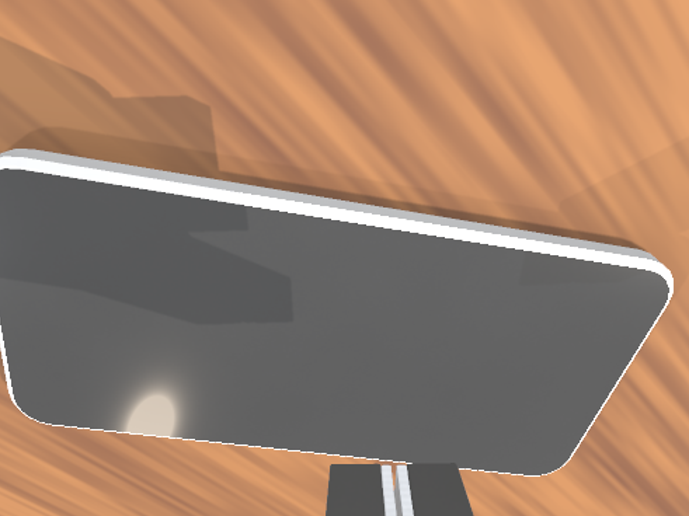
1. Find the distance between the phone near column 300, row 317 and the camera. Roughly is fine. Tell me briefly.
It's about 13 centimeters away.
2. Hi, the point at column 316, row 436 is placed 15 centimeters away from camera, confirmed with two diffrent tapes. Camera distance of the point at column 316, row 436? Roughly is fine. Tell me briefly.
The answer is 15 centimeters.
